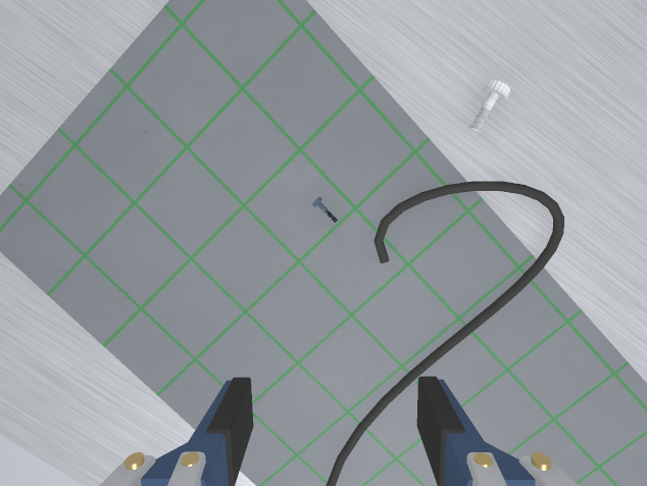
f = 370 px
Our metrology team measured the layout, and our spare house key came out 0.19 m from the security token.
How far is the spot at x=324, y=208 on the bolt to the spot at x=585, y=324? The vector from the spot at x=324, y=208 on the bolt to the spot at x=585, y=324 has a length of 0.193 m.
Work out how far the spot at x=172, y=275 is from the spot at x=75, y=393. A straight line from the spot at x=172, y=275 to the spot at x=75, y=393 would be 0.121 m long.
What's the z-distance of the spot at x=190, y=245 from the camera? The distance from the camera to the spot at x=190, y=245 is 0.248 m.
